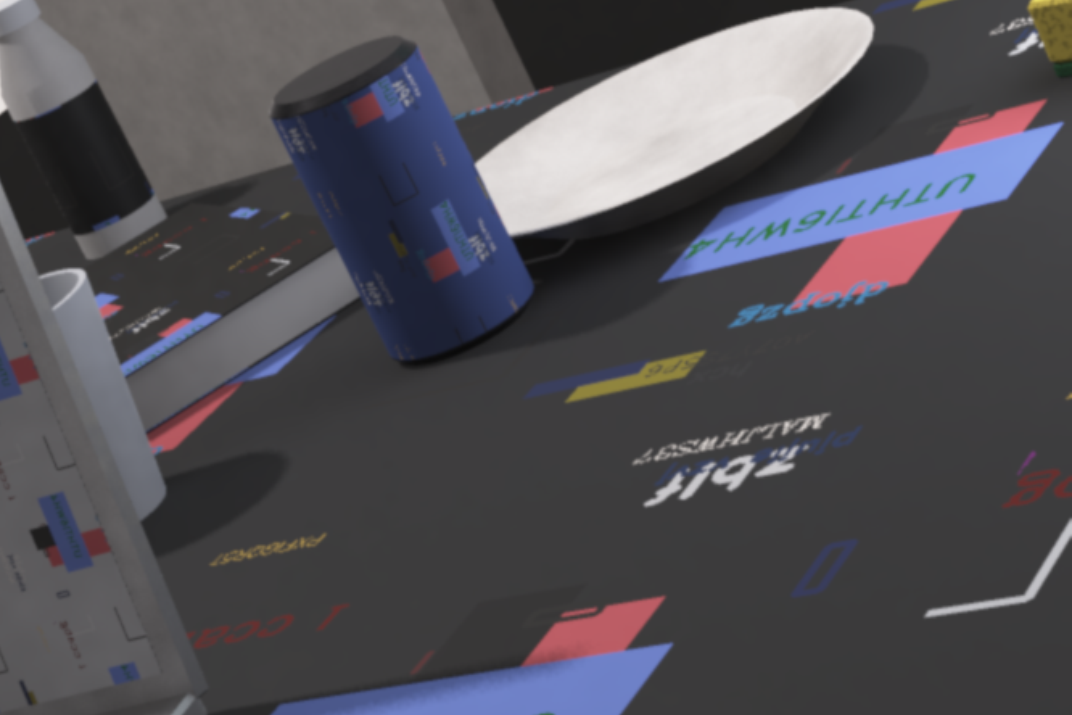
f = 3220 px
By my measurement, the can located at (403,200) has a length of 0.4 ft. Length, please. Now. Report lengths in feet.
You said it's 0.4 ft.
